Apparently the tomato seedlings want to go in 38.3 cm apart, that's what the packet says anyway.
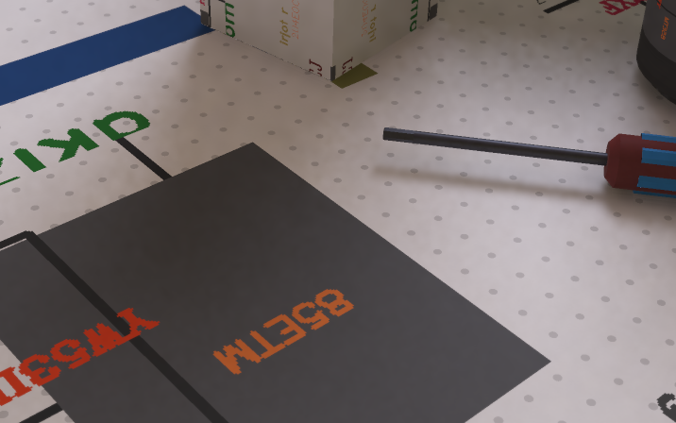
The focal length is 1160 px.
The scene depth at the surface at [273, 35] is 42.9 cm.
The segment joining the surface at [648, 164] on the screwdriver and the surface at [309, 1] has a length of 13.3 cm.
